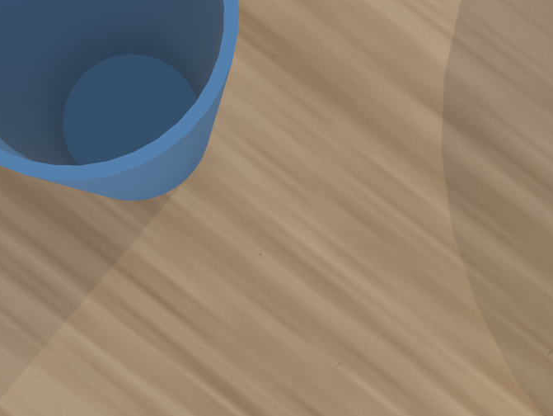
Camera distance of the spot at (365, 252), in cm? 33.9 cm
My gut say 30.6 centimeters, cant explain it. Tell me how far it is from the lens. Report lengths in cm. 33.9 cm
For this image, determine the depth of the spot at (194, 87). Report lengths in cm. 33.3 cm
